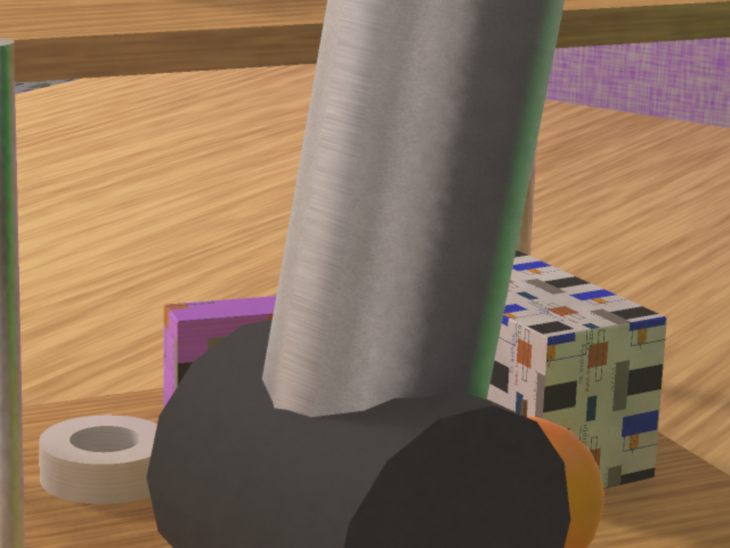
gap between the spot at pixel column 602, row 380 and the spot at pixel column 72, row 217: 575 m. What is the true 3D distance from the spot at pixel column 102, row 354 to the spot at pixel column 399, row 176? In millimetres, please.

659 mm

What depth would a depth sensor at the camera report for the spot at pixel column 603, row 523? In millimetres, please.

875 mm

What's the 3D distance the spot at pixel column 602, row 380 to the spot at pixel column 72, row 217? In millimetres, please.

Roughly 575 mm. The 575 m figure must have the wrong number or unit.

